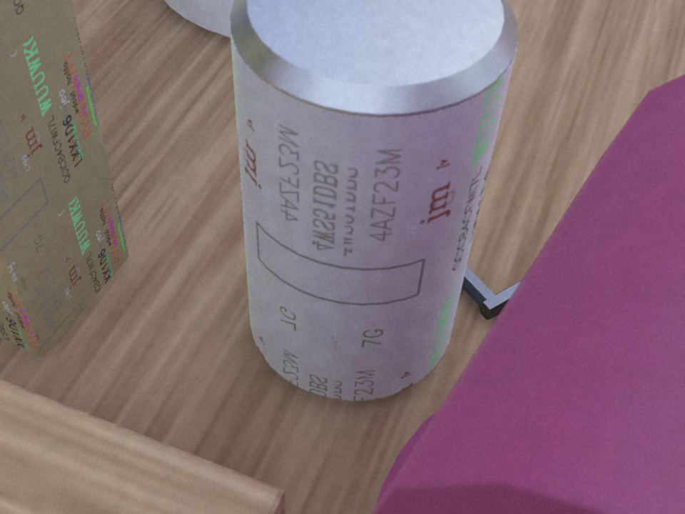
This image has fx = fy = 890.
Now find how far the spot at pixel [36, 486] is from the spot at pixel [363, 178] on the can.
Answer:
about 11.3cm
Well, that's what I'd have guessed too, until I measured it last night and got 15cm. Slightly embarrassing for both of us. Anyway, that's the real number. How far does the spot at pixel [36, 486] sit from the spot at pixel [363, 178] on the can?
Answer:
15cm
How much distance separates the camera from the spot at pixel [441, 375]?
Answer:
about 37.4cm
